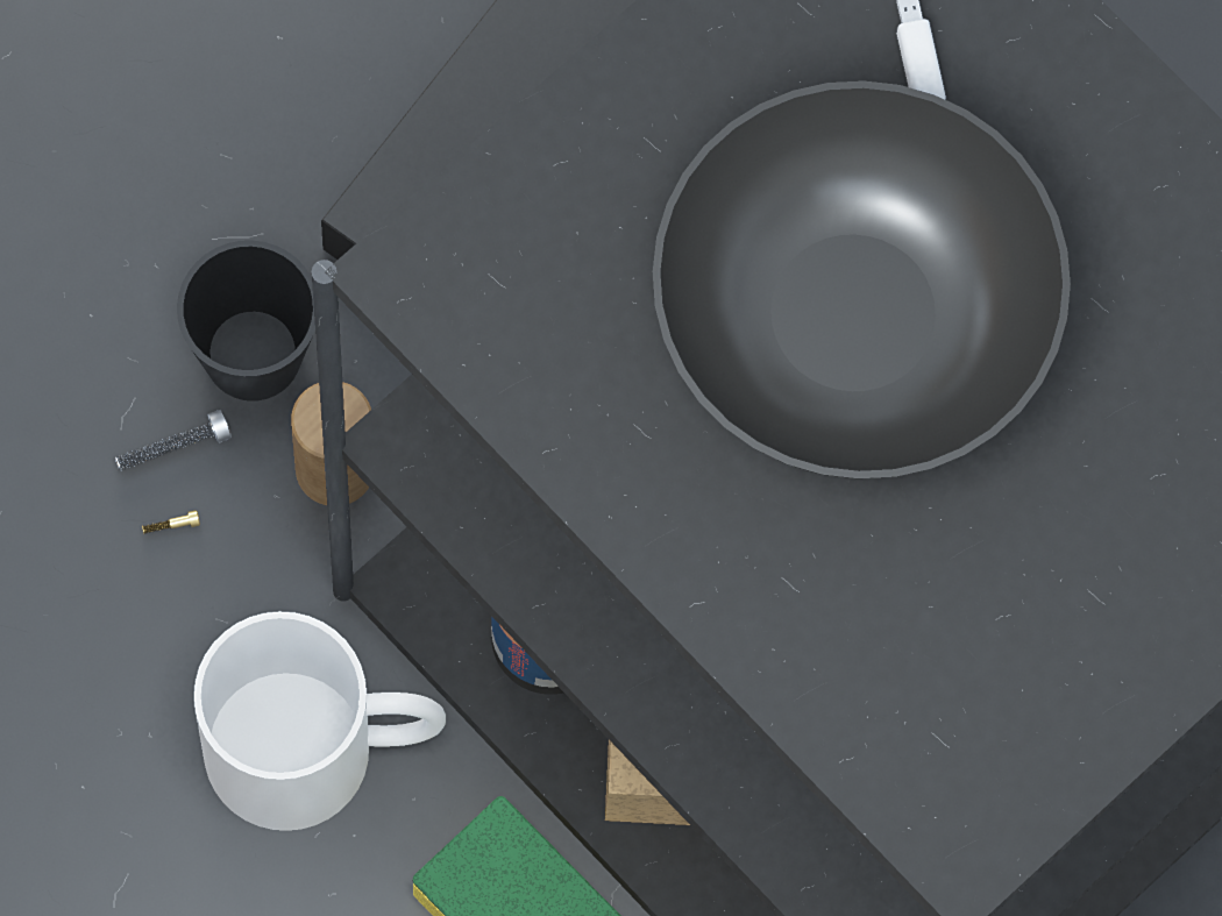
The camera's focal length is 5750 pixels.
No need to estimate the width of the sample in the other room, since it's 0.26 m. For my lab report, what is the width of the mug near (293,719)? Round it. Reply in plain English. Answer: My estimate is 0.1 m.
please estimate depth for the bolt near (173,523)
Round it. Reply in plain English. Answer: It's about 2.8 m away.
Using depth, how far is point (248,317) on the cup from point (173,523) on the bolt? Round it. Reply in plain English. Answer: Around 0.1 m, point to point.
